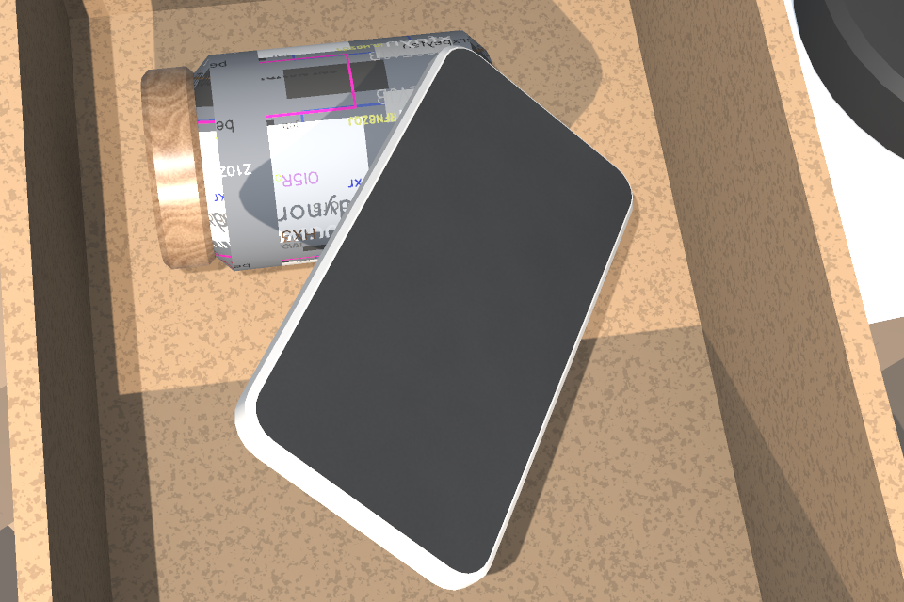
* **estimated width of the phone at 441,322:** 73 mm
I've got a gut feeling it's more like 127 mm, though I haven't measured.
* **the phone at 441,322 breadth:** 73 mm
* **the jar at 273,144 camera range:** 467 mm
